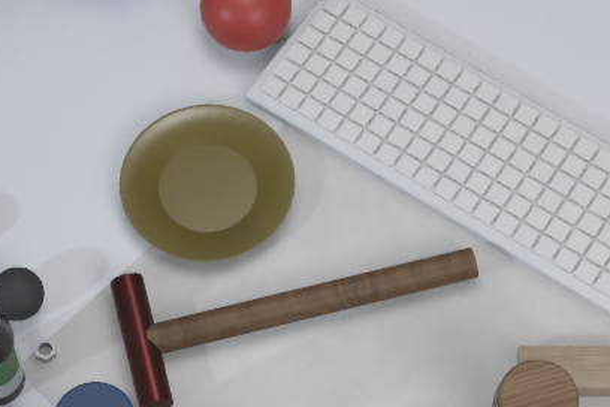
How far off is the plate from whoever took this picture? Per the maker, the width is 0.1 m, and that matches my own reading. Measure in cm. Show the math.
Physical span = 10.0 cm (as stated)
Endpoints: (120, 183), (295, 183)
Span in pixels = 295 - 120 = 175 px
Focal length ≈ 2280 px
Depth = focal length * physical span / span in pixels = 2280 * 10.0 / 175 = 130.3 cm
